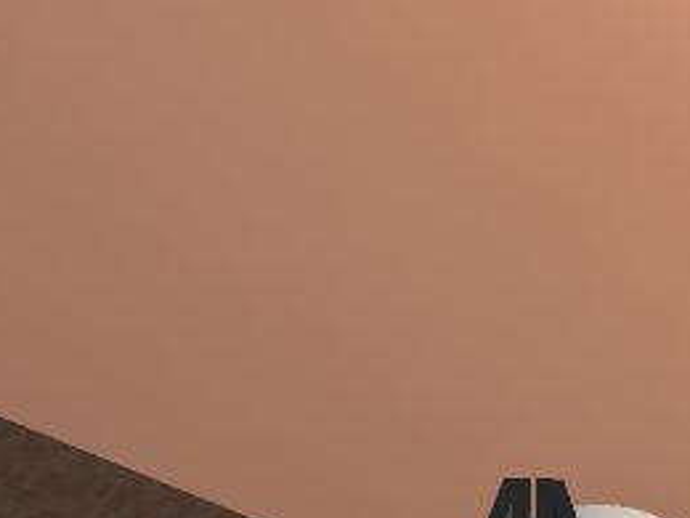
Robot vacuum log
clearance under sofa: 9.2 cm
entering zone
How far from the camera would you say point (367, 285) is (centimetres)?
40.3
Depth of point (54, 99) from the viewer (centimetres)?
36.6
